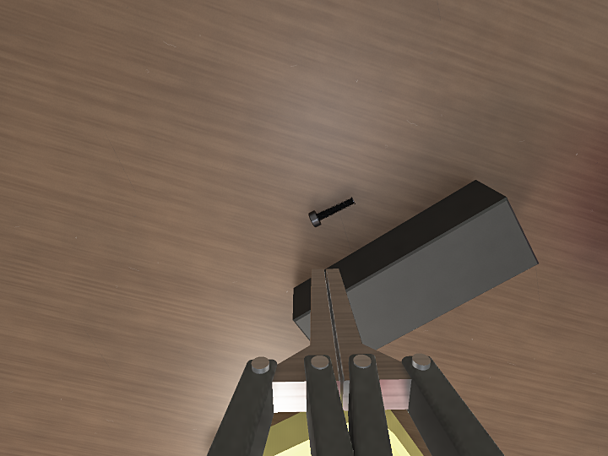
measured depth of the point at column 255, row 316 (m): 0.3
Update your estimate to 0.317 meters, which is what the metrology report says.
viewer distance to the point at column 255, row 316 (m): 0.317
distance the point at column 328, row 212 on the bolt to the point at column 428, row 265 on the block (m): 0.078
